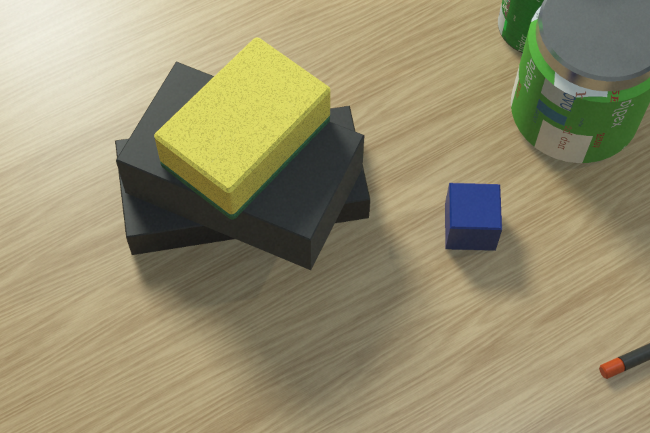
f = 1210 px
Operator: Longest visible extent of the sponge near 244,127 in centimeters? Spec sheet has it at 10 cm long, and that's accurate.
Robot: 10 cm
